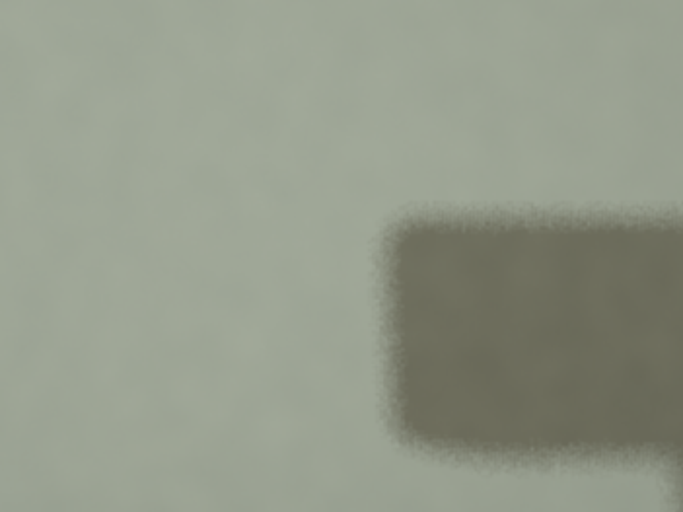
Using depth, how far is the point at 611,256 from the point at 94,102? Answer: roughly 55 millimetres
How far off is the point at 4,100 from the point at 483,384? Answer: roughly 58 millimetres
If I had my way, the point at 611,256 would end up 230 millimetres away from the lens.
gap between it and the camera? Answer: roughly 127 millimetres
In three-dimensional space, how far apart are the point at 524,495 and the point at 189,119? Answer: roughly 54 millimetres
